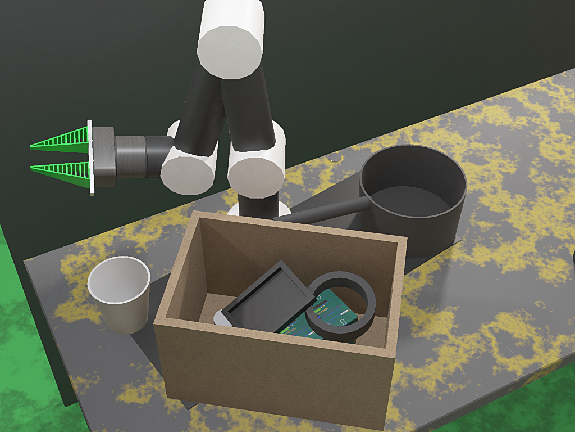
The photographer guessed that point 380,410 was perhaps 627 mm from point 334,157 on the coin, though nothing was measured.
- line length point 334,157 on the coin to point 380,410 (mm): 549
